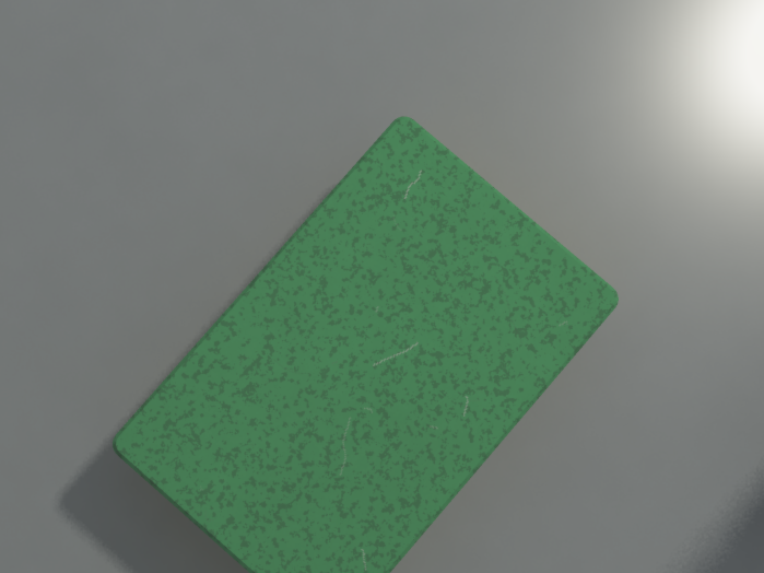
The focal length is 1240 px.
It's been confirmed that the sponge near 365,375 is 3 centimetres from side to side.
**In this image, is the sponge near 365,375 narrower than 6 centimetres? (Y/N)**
Y

